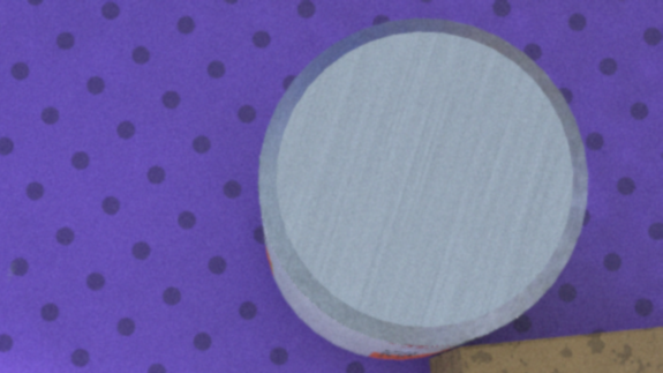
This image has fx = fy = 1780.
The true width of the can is 7.4 cm.
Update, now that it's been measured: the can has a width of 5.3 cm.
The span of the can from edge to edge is 5.3 cm.
